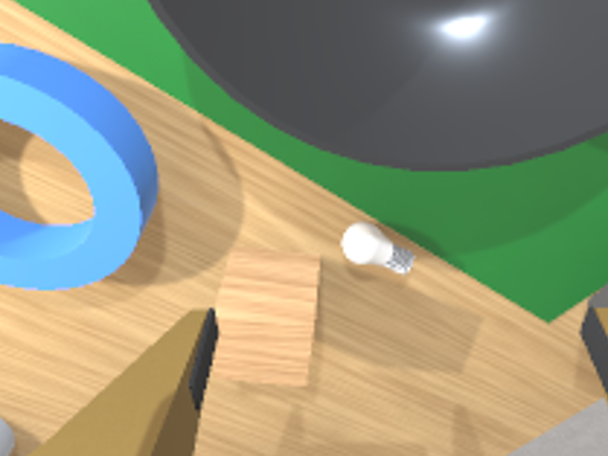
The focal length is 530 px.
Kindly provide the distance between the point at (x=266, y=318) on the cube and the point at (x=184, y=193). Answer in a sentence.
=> The 3D distance between the point at (x=266, y=318) on the cube and the point at (x=184, y=193) comes to 69 millimeters.
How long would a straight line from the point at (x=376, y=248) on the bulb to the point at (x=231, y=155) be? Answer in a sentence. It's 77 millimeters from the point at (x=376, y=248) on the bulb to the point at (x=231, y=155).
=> In the real scene, the point at (x=376, y=248) on the bulb and the point at (x=231, y=155) are separated by 77 millimeters, point to point.
